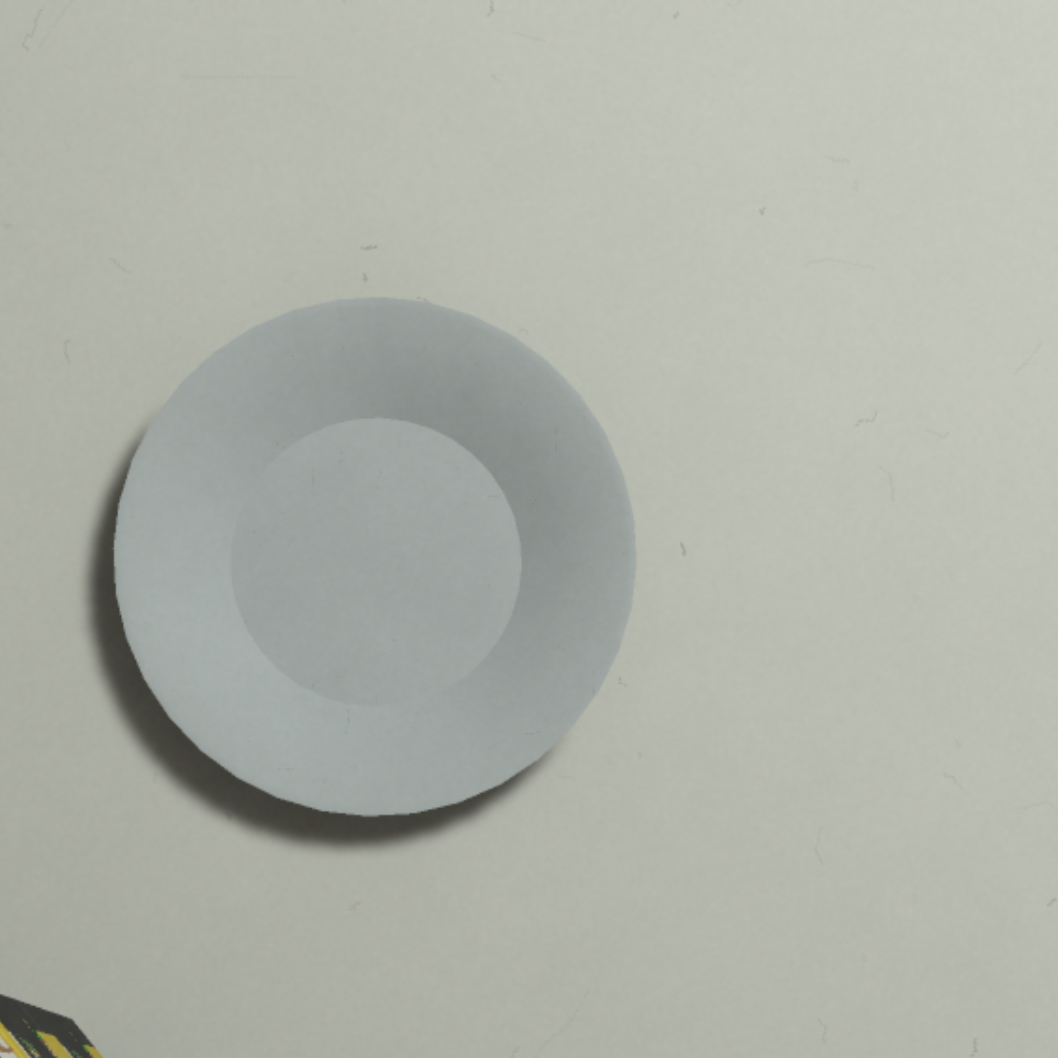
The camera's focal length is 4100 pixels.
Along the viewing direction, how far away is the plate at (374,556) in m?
1.28 meters

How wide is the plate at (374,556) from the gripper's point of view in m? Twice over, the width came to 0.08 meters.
0.08 meters

